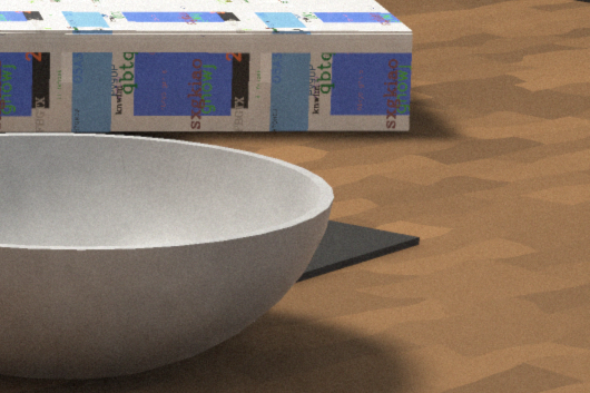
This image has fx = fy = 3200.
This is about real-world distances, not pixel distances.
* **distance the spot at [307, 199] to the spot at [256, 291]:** 2 in
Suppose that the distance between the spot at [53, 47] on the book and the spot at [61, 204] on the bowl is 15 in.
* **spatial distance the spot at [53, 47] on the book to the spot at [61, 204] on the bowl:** 15 in
